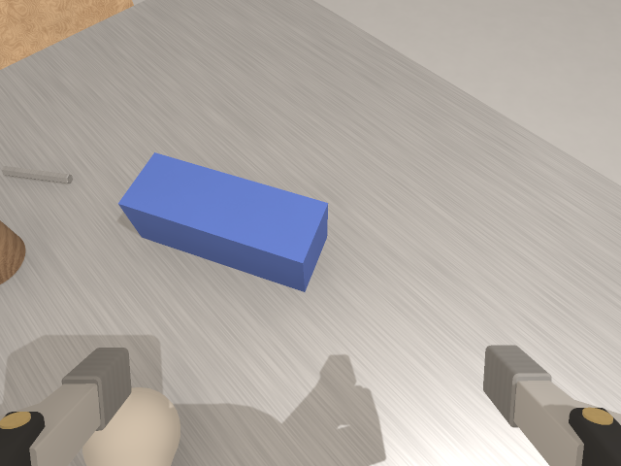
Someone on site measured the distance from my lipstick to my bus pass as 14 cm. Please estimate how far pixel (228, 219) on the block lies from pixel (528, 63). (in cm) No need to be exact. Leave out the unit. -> 155
